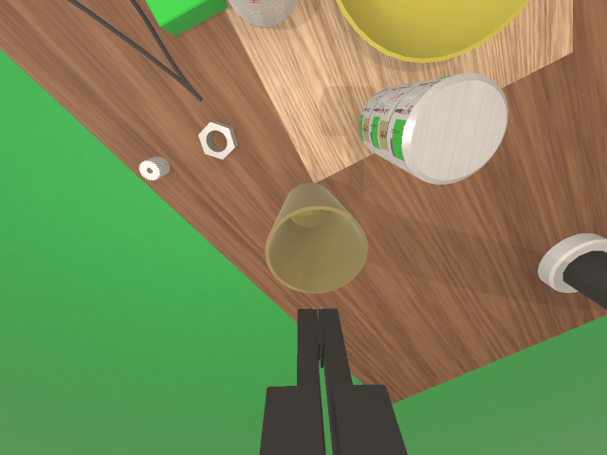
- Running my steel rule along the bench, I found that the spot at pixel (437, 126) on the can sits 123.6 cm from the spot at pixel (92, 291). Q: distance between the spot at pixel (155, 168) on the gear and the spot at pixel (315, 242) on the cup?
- About 14.1 cm
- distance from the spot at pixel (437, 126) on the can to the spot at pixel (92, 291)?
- 123.6 cm
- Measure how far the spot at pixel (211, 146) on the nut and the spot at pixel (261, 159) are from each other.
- About 4 cm
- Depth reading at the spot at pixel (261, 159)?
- About 20.6 cm
